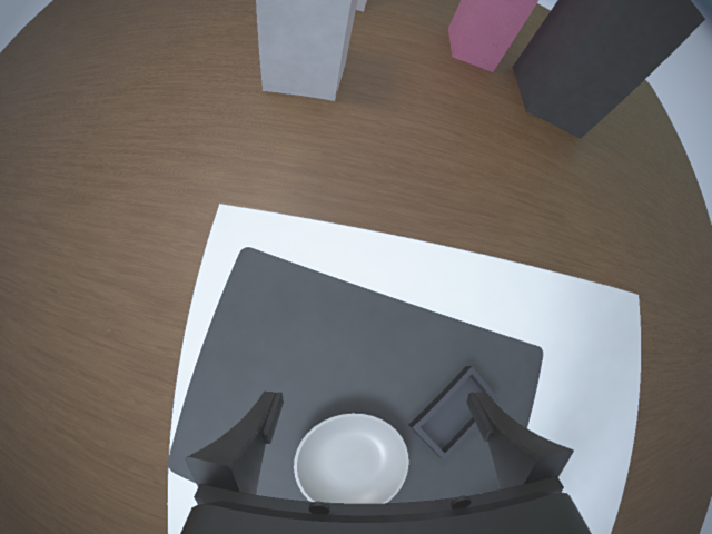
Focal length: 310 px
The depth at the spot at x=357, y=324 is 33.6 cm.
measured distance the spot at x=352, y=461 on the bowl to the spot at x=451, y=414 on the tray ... 12.4 cm.
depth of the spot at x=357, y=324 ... 33.6 cm.
